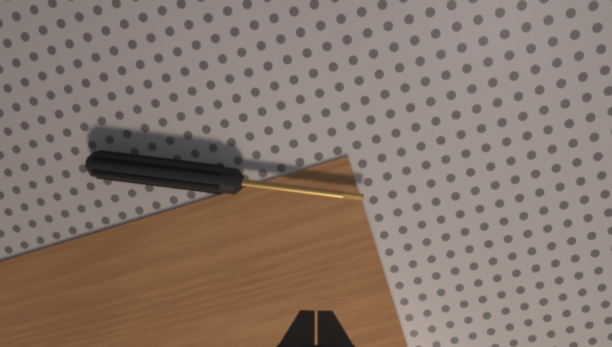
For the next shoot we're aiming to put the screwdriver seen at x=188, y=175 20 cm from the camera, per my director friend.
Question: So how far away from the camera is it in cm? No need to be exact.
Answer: 24 cm.

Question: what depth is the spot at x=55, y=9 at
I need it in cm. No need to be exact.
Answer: 24 cm.

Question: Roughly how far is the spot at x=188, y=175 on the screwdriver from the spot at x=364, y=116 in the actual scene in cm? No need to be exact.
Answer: 9 cm.

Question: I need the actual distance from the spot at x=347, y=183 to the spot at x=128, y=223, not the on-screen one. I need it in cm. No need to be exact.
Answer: 12 cm.

